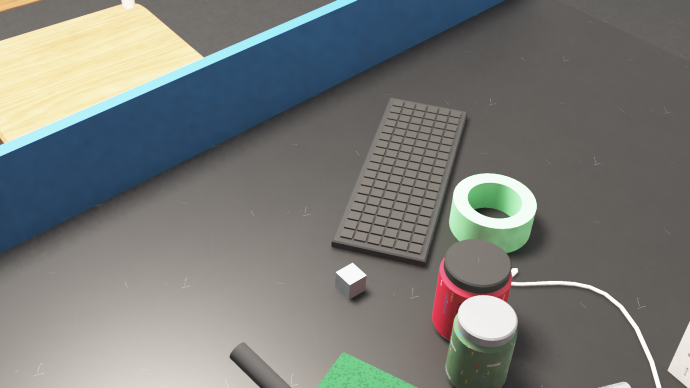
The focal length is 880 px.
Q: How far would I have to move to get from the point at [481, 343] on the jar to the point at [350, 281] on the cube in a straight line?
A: Approx. 21.7 centimetres
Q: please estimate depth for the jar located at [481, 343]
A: Approx. 97 centimetres
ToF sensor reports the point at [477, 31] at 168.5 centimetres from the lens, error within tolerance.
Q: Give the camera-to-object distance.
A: 168.5 centimetres
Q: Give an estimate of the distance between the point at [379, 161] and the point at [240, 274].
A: Approx. 29.9 centimetres
